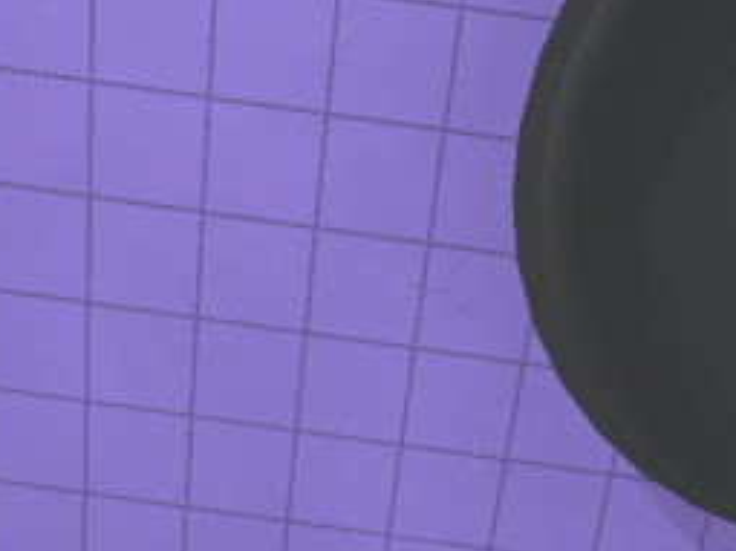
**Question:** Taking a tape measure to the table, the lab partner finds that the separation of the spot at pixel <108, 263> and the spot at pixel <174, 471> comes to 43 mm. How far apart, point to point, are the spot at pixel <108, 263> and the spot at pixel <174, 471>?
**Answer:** 43 mm.

